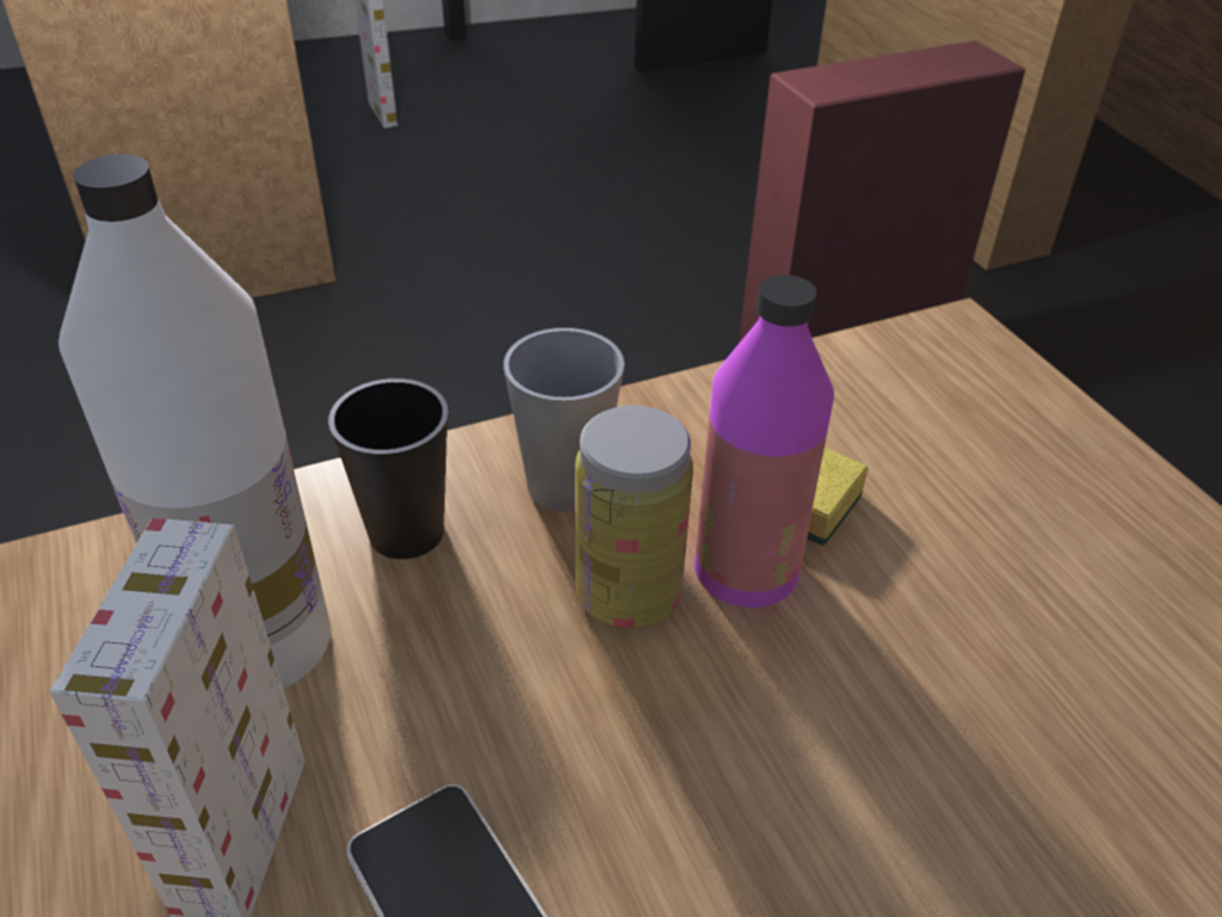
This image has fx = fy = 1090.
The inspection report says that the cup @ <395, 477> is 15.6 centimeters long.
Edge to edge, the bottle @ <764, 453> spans 8.9 centimeters.
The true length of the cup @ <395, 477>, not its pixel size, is 15.6 centimeters.
